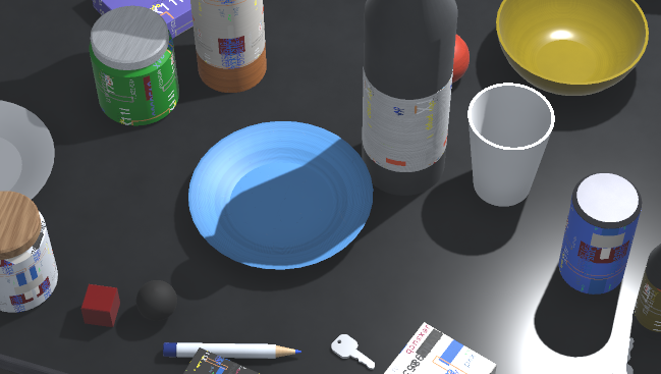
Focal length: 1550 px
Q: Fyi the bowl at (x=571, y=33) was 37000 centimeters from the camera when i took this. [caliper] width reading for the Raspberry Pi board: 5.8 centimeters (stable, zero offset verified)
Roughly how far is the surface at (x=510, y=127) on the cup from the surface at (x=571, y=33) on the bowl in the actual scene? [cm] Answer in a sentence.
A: It's about 20 centimeters.
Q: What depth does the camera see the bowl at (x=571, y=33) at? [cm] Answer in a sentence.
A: I think there's been a mix-up: it looks like 174 centimeters, not 37000 centimeters.
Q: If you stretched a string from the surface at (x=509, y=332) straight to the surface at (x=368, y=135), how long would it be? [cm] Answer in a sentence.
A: That's roughly 25 centimeters.
